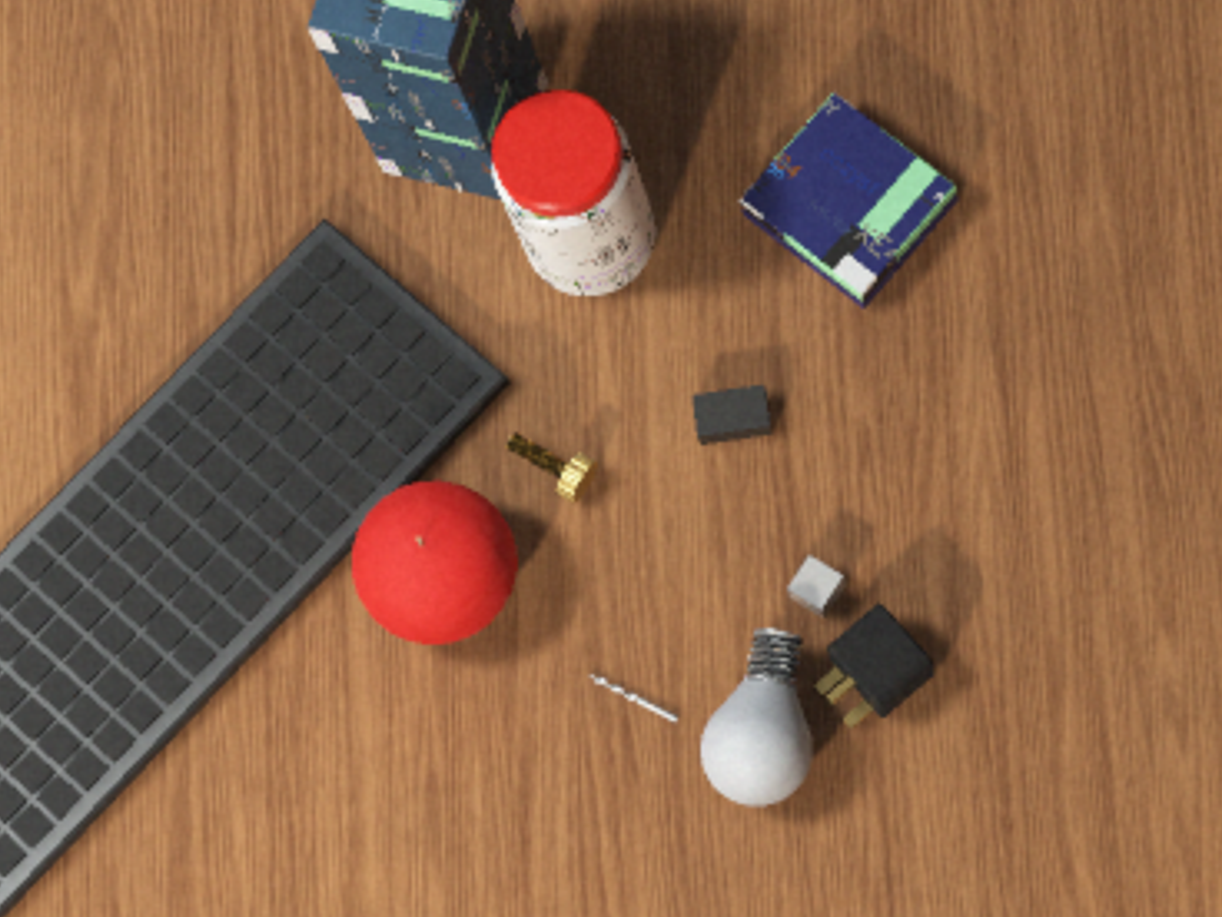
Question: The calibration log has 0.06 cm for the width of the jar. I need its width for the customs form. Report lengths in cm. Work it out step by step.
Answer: 0.06 cm can't be right, so I'll go by the picture.
Depth ≈ 198.8 cm
Endpoints: (510, 214), (635, 170)
Size in pixels = √((635 − 510)² + (214 − 170)²) = 133 px
Focal length ≈ 4110 px
True size = depth × size in pixels / focal length = 198.8 × 133 / 4110 = 6.4 cm
